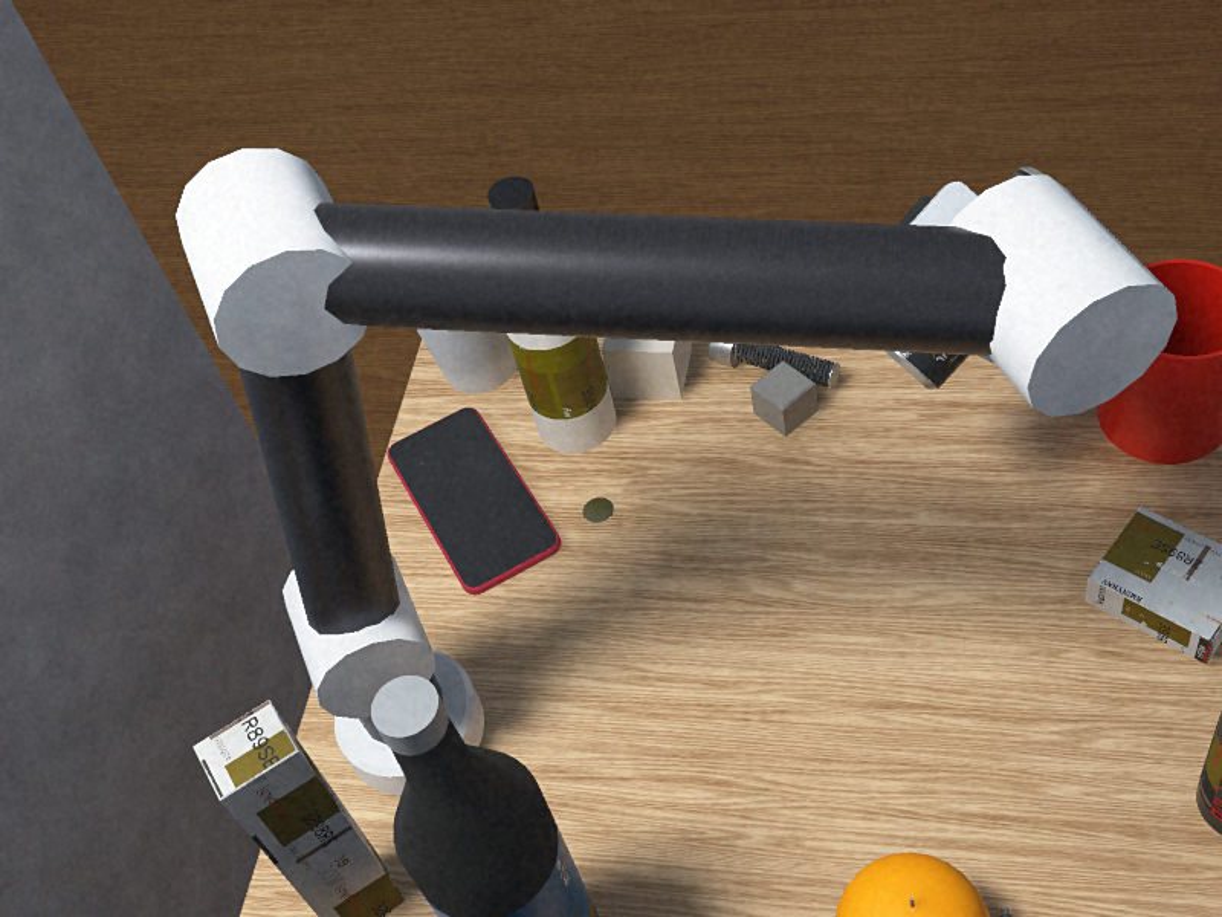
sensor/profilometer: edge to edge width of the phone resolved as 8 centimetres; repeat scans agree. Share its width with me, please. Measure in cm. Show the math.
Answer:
Real span = 8.0 cm (from the question)
So the width is 8.0 cm.
